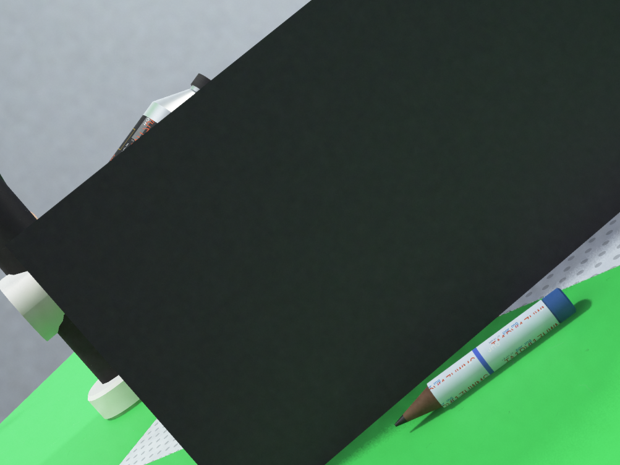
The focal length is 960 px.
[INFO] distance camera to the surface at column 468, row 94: 58 centimetres
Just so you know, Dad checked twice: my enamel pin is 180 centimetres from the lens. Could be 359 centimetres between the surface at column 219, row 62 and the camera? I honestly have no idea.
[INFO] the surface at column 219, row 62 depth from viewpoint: 342 centimetres
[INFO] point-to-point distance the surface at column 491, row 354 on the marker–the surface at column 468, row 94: 16 centimetres
